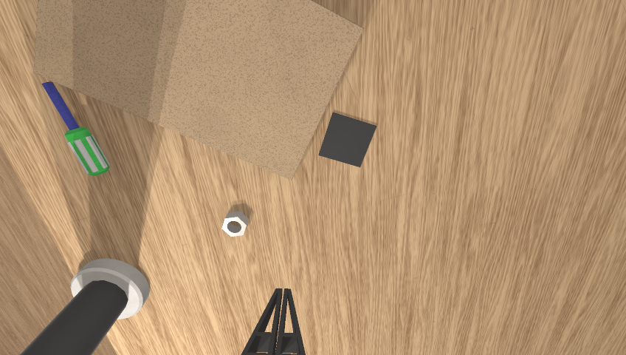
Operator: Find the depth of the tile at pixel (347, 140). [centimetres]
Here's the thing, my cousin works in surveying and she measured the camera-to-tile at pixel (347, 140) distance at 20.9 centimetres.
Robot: 20.9 centimetres, going by the figure you gave.
